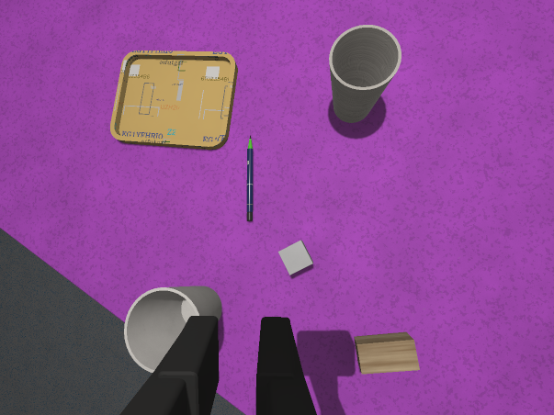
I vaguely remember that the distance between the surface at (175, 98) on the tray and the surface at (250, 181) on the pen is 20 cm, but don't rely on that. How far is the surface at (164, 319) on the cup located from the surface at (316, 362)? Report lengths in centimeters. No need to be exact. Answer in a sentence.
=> Going straight from the surface at (164, 319) on the cup to the surface at (316, 362) covers 20 cm.
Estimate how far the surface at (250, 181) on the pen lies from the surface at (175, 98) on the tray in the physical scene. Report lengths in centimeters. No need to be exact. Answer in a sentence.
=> In the real scene, the surface at (175, 98) on the tray and the surface at (250, 181) on the pen are separated by 18 cm, point to point.
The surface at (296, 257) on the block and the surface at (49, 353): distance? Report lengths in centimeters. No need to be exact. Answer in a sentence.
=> The vector from the surface at (296, 257) on the block to the surface at (49, 353) has a length of 135 cm.
